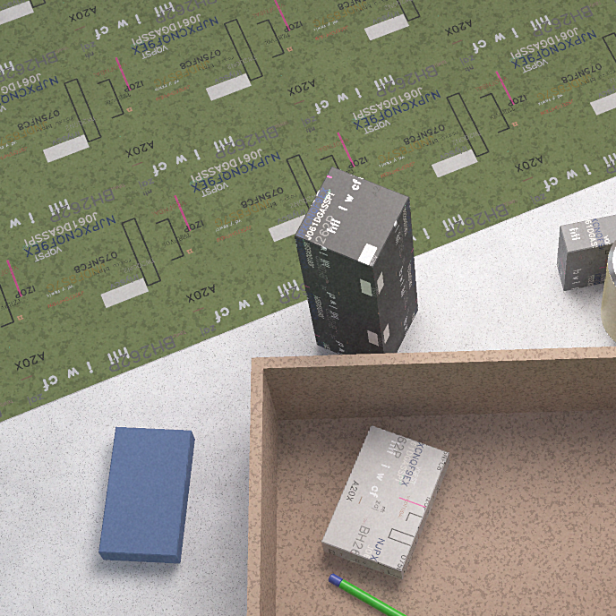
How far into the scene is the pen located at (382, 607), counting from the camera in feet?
I'd estimate 5 feet.
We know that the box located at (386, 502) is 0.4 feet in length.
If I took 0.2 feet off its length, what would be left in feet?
Going by the figure you gave, it's 0.2 feet.
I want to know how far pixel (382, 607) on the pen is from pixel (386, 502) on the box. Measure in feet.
Straight line: 0.3 feet.
